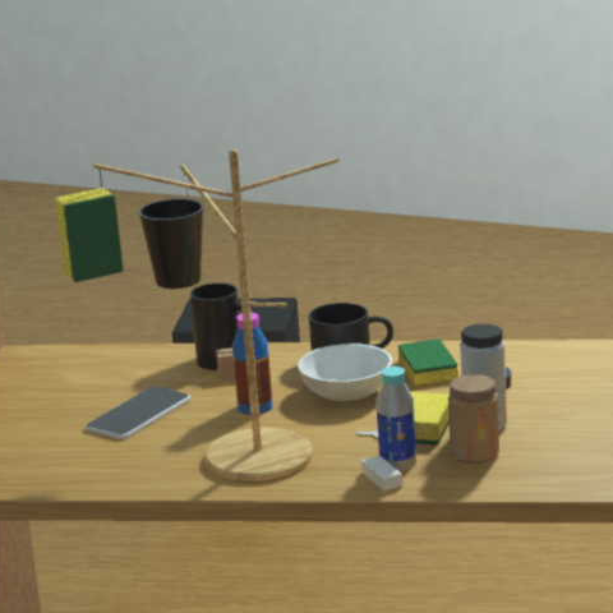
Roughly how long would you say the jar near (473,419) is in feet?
0.4 feet
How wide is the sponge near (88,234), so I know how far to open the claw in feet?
0.2 feet
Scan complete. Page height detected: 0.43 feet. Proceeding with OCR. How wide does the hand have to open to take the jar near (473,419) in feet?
0.2 feet
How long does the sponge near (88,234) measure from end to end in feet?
0.4 feet
